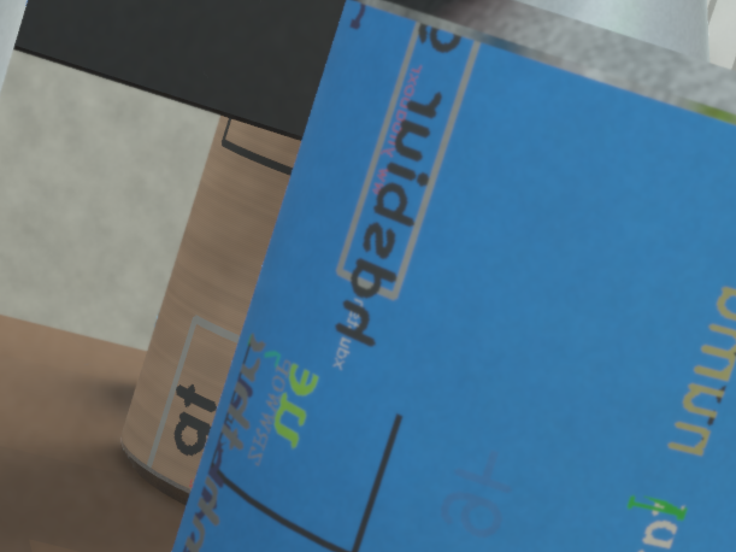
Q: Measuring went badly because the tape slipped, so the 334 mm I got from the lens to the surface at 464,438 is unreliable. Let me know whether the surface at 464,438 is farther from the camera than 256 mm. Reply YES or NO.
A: NO.
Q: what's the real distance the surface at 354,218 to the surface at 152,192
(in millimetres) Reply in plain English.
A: Estimated: 3597 mm.
